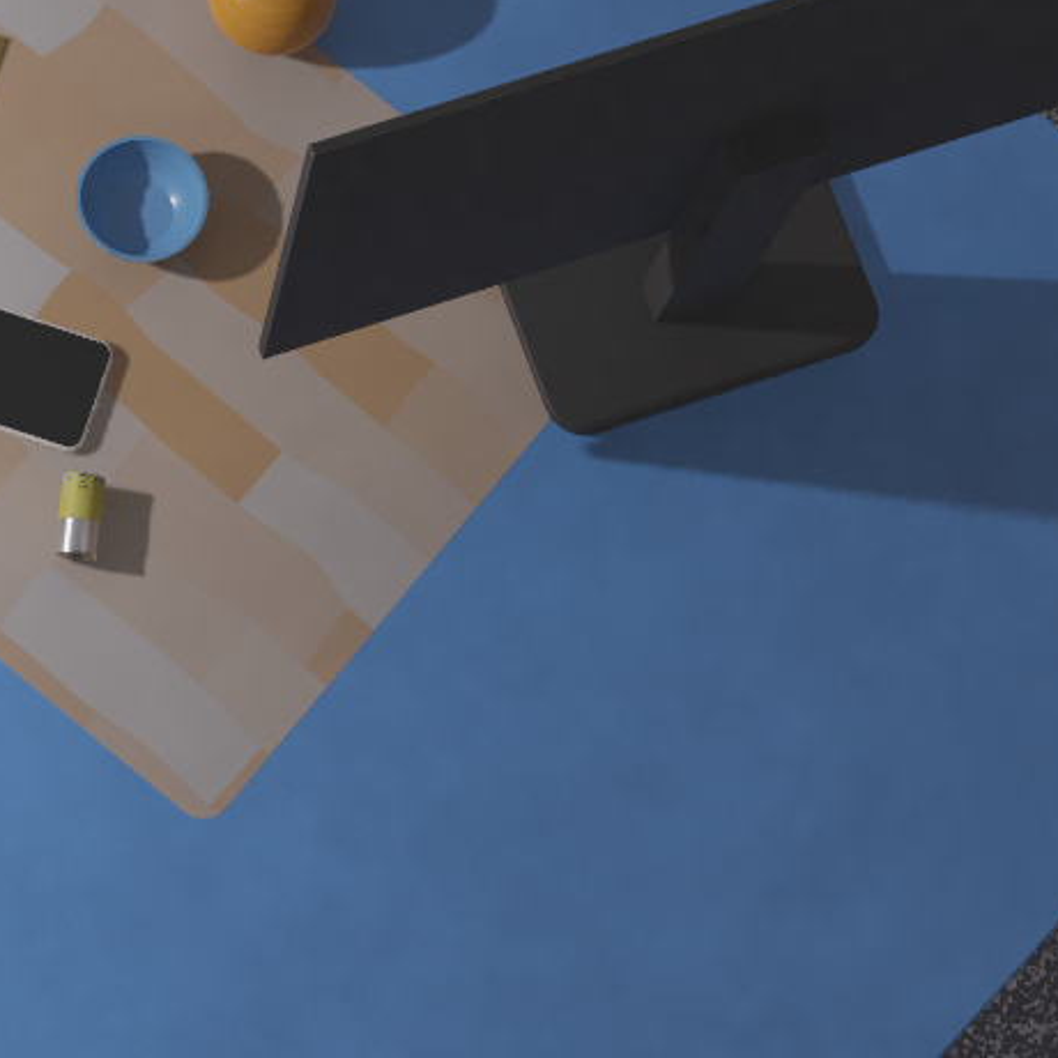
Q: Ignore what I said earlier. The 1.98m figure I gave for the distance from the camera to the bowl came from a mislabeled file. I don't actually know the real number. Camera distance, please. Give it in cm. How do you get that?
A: True size ≈ 8.1 cm
Edges: (77, 198), (208, 198)
Size in the image = 208 − 77 = 131 px
Focal length ≈ 3780 px
Depth = focal length × true size / size in the image = 3780 × 8.1 / 131 = 233.7 cm
